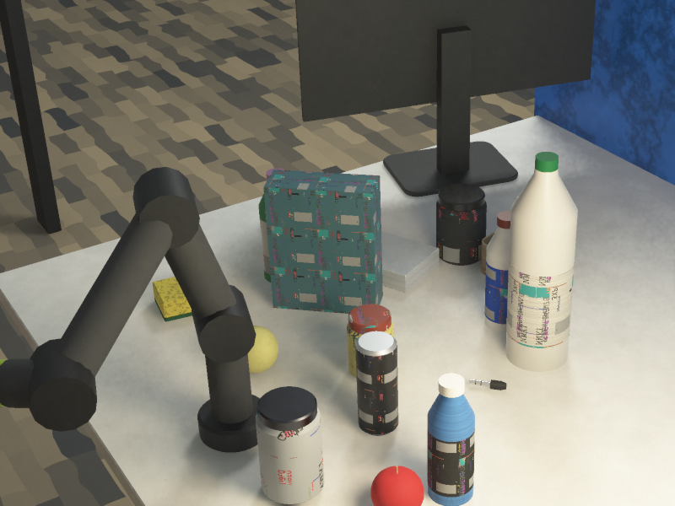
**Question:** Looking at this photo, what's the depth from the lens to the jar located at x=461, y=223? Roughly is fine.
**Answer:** 188 centimetres, roughly.

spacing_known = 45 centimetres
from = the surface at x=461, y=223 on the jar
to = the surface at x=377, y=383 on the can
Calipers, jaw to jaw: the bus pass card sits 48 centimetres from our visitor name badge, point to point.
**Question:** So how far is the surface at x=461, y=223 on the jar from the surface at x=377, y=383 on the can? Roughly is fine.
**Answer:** The answer is 45 centimetres.

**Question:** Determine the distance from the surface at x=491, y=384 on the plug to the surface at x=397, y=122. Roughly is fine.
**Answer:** 243 centimetres

